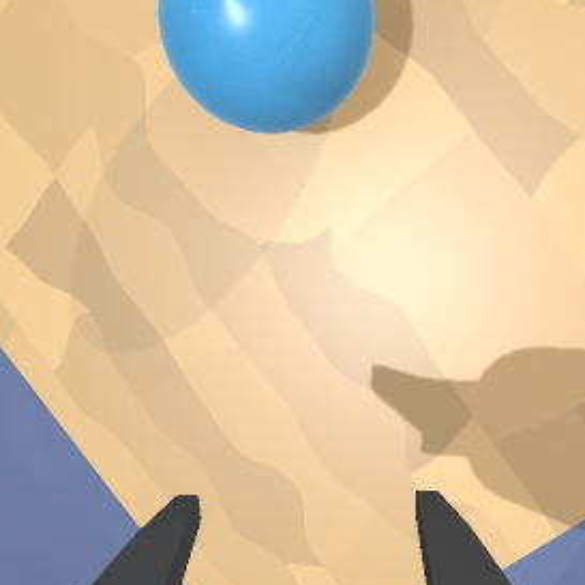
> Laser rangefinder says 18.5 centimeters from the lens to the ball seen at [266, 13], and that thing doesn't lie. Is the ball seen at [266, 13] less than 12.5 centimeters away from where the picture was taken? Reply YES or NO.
NO
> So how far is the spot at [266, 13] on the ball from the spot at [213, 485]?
17.7 centimeters
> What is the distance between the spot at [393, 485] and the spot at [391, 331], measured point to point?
5.8 centimeters
